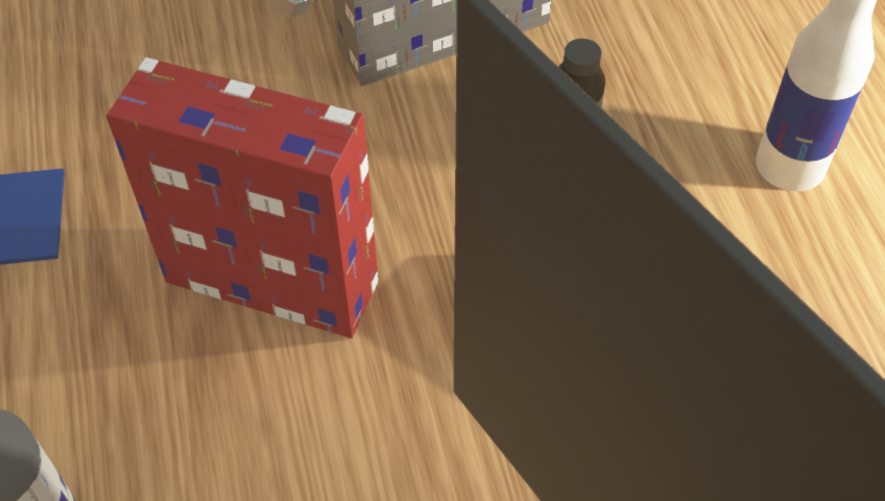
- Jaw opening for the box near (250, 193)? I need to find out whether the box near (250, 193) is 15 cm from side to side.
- 18.4 cm
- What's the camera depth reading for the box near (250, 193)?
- 79.3 cm
